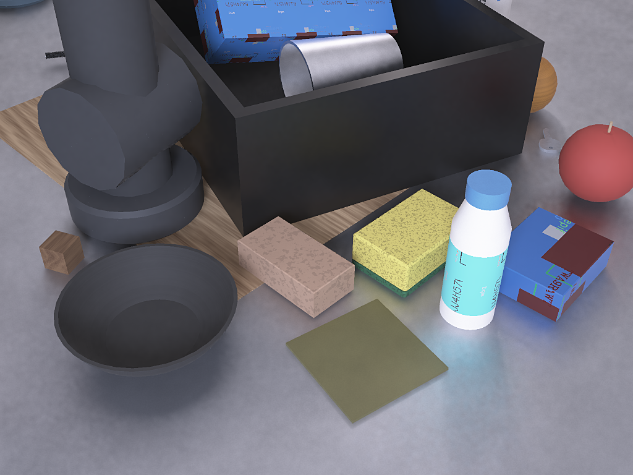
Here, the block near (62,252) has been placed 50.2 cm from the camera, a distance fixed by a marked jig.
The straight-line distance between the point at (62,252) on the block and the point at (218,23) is 22.5 cm.
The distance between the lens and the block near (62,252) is 50.2 cm.
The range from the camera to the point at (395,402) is 43.4 cm.
